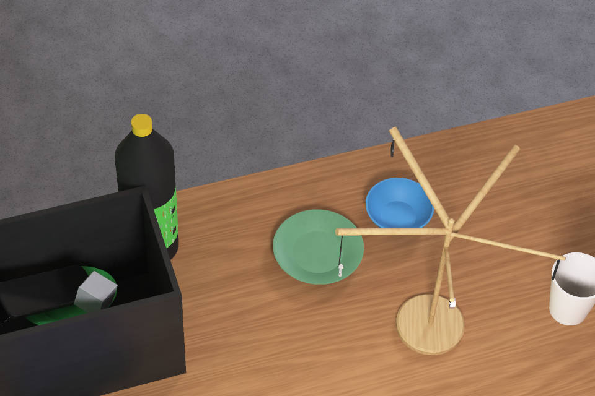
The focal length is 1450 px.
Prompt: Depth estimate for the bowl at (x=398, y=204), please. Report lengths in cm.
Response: 240 cm

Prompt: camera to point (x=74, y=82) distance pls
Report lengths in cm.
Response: 339 cm

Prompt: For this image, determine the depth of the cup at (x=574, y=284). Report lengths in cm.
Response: 213 cm

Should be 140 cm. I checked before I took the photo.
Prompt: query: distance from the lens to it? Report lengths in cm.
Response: 140 cm

